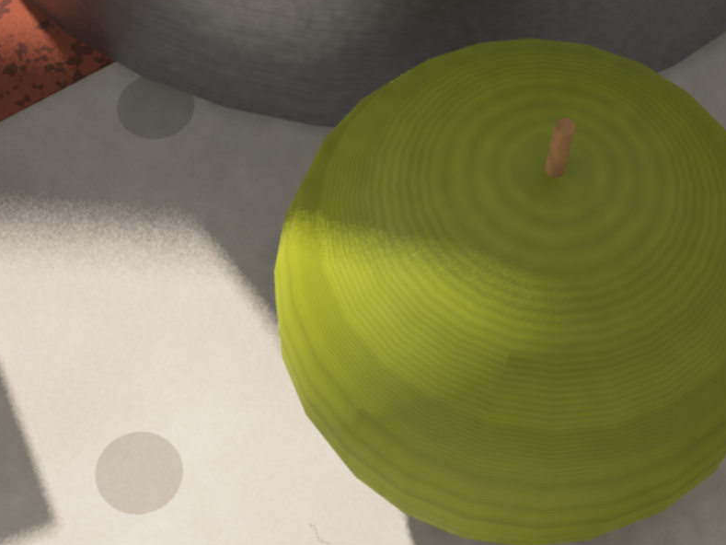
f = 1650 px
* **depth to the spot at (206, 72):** 287 mm.
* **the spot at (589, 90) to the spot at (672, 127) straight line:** 12 mm.
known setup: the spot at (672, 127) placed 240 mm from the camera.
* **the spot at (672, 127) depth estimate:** 240 mm.
